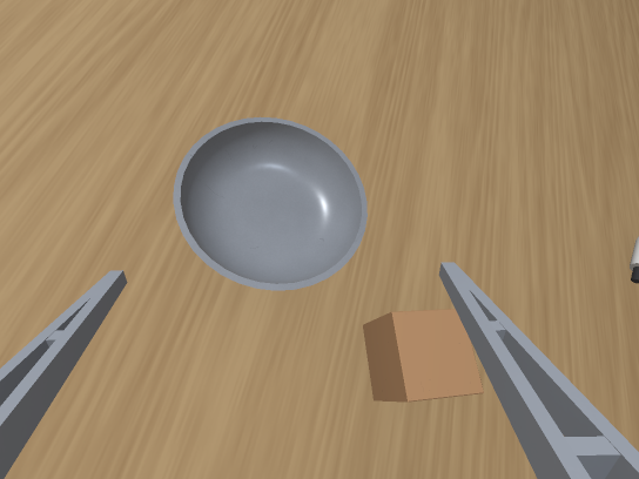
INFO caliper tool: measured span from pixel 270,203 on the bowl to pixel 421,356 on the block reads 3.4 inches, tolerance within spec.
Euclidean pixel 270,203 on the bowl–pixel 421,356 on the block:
3.4 inches
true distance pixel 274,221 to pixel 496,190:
5 inches
